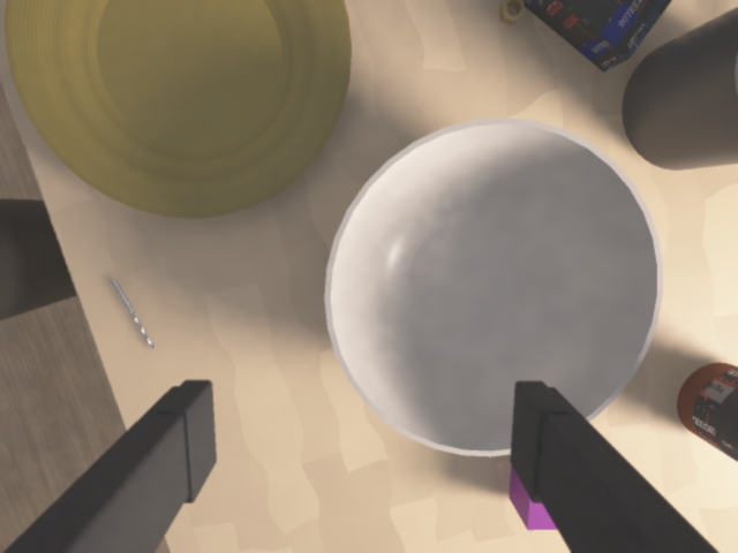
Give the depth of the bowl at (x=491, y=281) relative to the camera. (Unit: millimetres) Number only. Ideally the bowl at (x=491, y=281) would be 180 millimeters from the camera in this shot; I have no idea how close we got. 293
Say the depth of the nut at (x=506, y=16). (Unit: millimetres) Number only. 267
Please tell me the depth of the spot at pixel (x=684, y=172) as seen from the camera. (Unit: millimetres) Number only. 294
